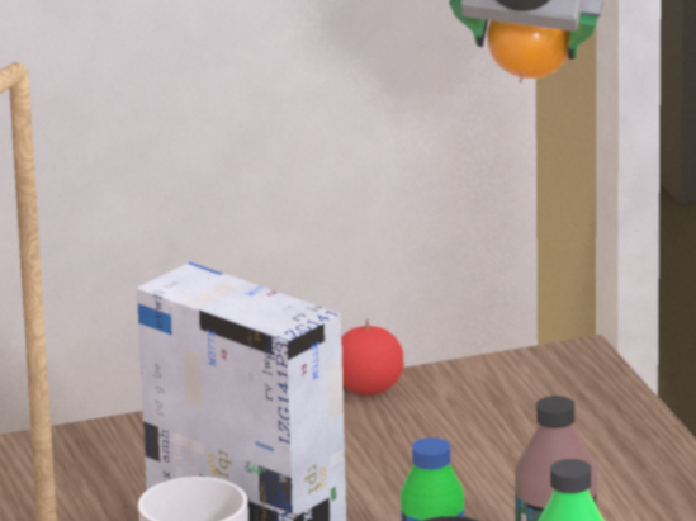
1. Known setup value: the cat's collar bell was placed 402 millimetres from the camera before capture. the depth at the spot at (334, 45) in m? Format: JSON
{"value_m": 3.57}
